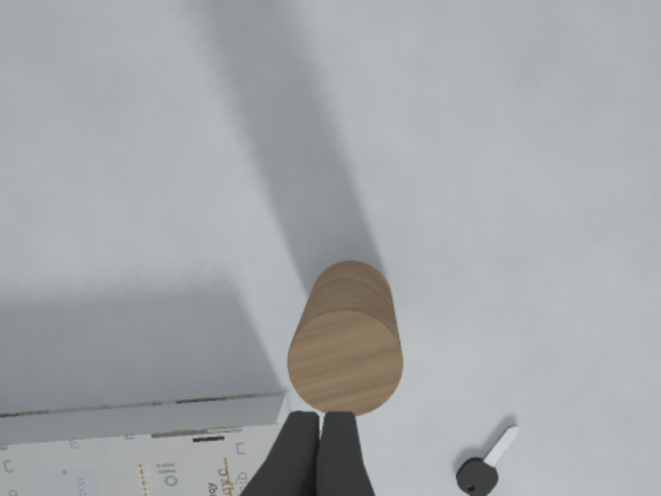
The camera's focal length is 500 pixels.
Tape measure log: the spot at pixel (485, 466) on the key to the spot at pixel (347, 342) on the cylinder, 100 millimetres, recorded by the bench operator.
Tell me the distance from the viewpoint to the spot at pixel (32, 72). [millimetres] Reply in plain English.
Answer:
That's 170 millimetres.
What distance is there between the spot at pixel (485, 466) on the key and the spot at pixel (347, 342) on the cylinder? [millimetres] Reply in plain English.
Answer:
From what you told me, 100 millimetres.
